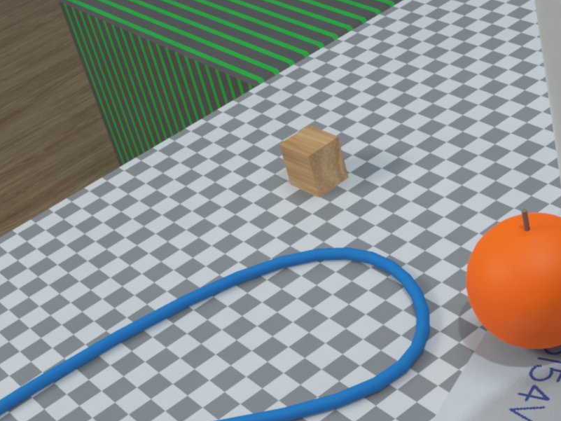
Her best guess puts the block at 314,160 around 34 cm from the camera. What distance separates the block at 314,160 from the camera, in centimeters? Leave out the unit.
69.1

